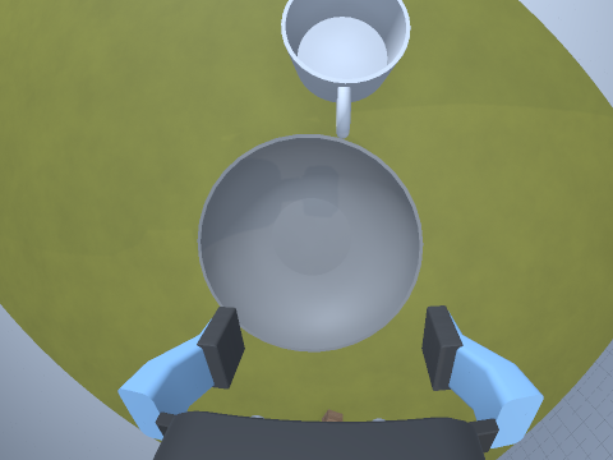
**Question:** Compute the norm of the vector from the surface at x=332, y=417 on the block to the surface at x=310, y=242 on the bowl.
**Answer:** 221 millimetres

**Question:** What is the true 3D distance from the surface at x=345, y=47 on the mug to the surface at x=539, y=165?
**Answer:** 238 millimetres

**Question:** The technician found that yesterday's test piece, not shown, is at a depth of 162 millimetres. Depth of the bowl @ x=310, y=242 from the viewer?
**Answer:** 324 millimetres

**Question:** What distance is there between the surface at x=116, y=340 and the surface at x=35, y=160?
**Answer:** 262 millimetres

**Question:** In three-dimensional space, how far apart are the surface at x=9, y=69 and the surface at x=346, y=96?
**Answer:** 491 millimetres

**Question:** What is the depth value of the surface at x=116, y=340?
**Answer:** 379 millimetres

